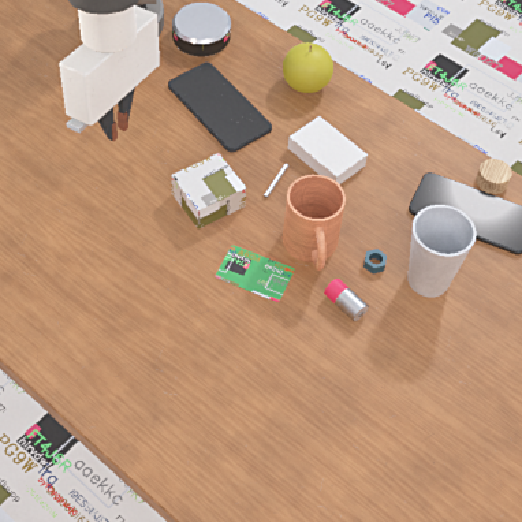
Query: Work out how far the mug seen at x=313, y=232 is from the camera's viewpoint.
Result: 1.29 metres
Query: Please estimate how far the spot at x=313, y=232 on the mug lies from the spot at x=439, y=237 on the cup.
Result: 0.15 metres
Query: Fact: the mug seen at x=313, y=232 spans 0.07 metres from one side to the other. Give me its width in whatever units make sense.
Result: 0.07 metres
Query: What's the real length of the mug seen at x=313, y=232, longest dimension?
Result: 0.11 metres
